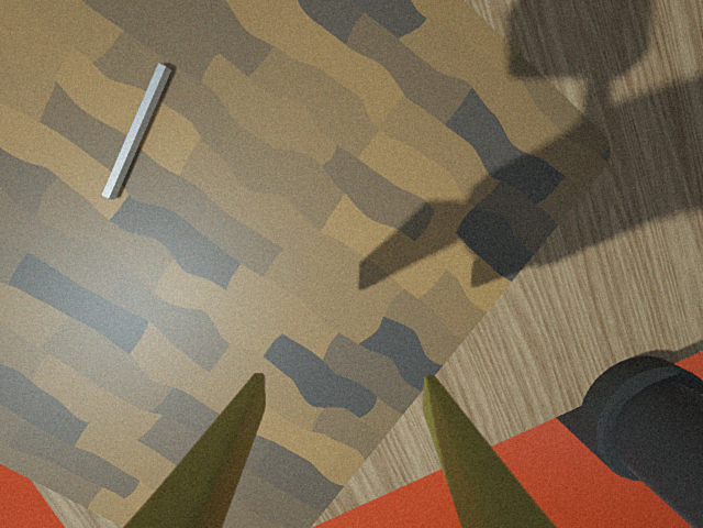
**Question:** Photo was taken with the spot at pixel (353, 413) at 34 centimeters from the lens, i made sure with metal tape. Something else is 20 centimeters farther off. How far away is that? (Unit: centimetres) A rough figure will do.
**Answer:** 54

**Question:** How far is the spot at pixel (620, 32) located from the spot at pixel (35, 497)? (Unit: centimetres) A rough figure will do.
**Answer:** 221

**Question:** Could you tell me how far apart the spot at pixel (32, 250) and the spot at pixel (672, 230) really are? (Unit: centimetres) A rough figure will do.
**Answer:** 53

